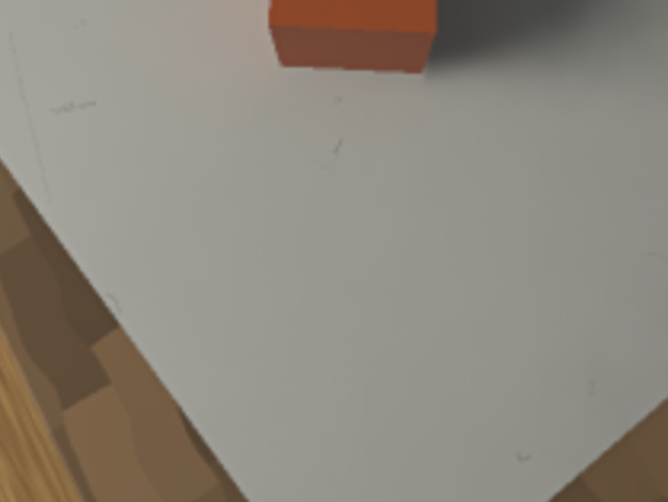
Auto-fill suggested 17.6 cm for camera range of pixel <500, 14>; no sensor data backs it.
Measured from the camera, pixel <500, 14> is 22.9 cm away.
